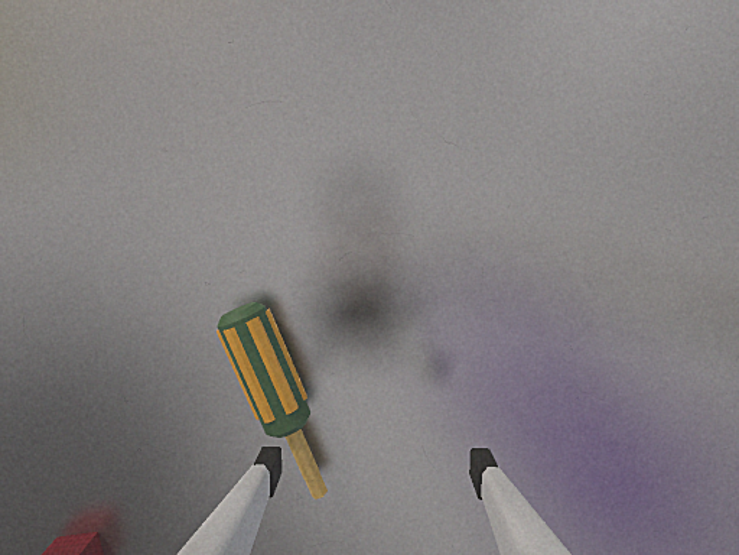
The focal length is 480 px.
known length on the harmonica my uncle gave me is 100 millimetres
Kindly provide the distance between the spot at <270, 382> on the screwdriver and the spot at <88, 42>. Approx. 159 millimetres.
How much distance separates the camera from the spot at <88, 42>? Approx. 196 millimetres.
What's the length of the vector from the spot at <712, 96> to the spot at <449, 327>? Approx. 150 millimetres.
